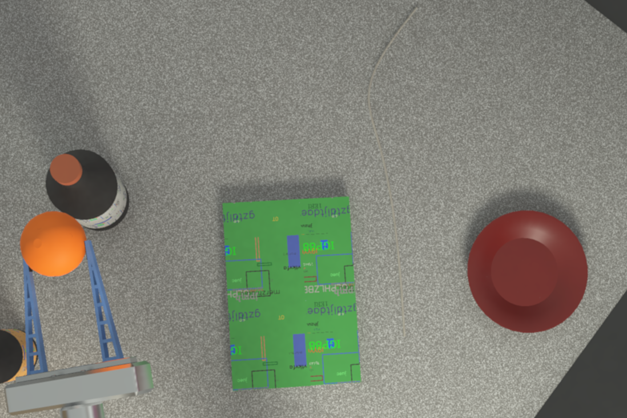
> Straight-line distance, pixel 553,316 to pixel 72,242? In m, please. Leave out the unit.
0.65
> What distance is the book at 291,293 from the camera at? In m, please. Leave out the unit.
1.41
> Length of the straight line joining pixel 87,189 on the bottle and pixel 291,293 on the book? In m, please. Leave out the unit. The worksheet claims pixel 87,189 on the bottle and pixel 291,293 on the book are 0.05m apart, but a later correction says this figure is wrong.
0.33
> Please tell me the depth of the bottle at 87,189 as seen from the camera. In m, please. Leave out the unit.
1.2
